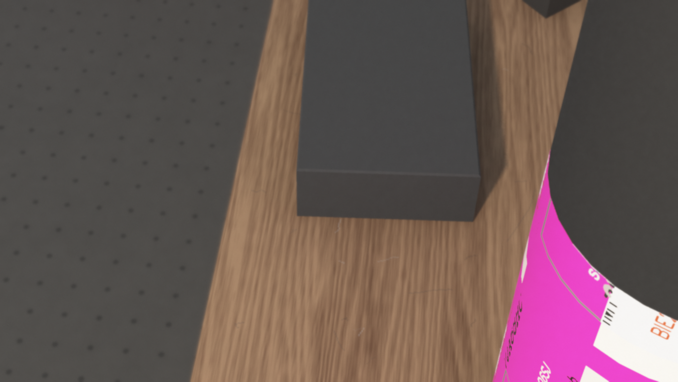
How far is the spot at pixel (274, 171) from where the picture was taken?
48 centimeters
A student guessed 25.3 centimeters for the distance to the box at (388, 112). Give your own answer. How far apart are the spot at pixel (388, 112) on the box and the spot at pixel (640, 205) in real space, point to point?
24.1 centimeters
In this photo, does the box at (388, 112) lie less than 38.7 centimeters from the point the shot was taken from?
Nope
